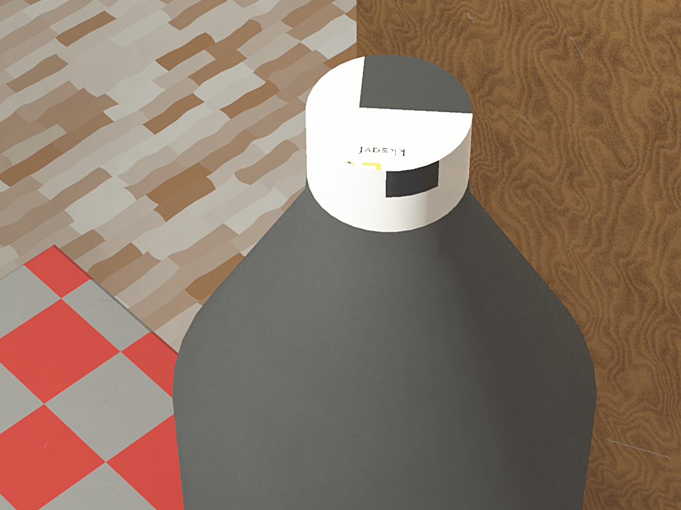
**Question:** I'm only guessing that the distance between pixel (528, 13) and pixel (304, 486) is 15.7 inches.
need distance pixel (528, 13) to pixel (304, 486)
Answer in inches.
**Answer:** roughly 15.3 inches

